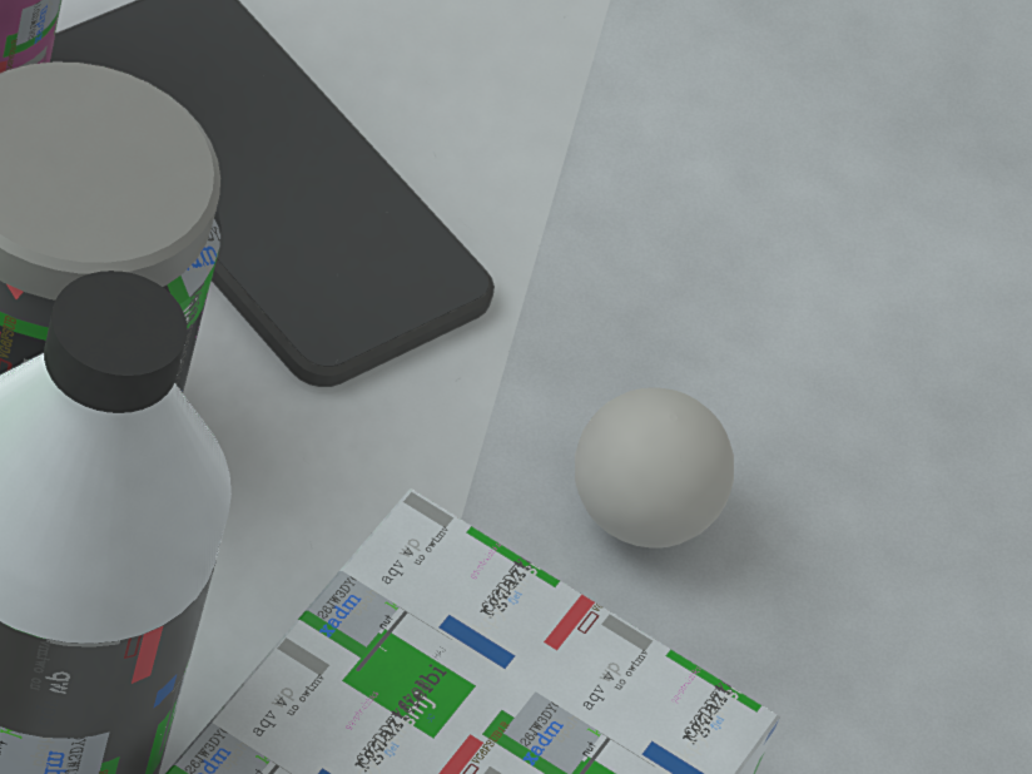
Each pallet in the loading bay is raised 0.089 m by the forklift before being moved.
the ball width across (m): 0.042
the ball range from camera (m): 1.159
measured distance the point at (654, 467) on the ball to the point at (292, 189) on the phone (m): 0.146
